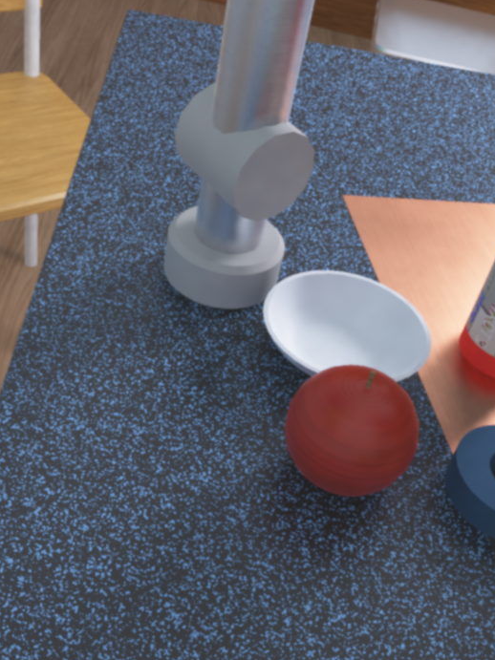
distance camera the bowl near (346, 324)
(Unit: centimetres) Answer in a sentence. Relative to the camera, the bowl near (346, 324) sits at a depth of 56 cm.
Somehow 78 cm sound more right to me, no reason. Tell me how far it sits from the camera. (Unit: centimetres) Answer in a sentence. The bowl near (346, 324) is at a depth of 56 cm.
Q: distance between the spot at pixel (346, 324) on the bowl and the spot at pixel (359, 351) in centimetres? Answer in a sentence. Going straight from the spot at pixel (346, 324) on the bowl to the spot at pixel (359, 351) covers 2.6 cm.
